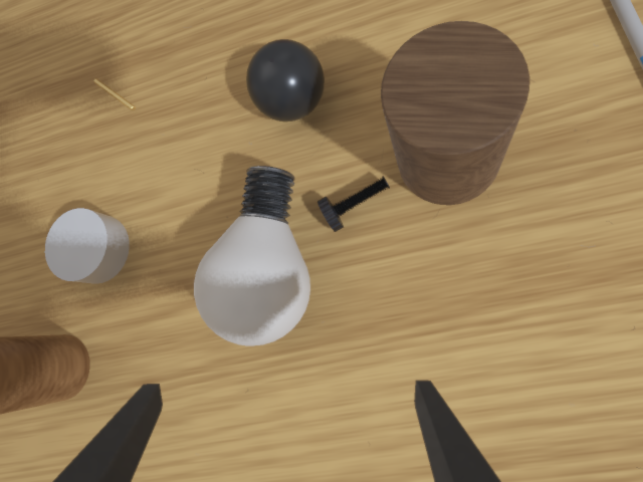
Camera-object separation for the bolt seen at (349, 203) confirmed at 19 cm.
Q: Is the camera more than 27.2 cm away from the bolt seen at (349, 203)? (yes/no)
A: no
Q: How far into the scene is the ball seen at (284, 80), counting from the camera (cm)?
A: 18.2 cm
